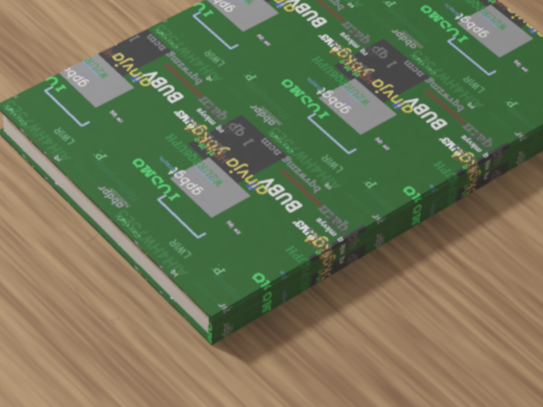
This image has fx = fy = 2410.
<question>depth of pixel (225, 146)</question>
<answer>876 mm</answer>
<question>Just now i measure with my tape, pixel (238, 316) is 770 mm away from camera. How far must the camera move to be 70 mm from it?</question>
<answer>700 mm</answer>
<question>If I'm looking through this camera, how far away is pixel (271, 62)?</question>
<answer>842 mm</answer>
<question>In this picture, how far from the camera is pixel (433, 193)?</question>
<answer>804 mm</answer>
